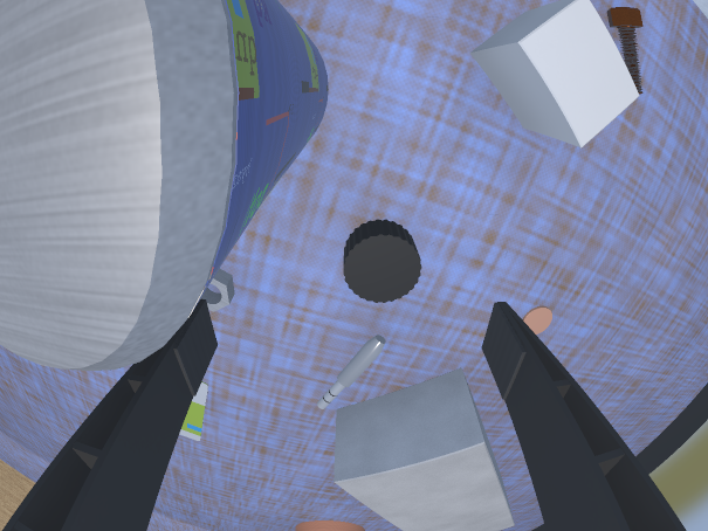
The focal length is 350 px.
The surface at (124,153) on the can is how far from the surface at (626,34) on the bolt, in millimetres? 187
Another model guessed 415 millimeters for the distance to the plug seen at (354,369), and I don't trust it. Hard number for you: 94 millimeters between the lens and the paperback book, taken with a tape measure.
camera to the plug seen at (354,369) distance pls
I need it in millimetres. 186
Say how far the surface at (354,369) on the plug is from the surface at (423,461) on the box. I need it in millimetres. 64
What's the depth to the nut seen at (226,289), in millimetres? 159
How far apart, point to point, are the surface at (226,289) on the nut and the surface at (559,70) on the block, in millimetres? 163
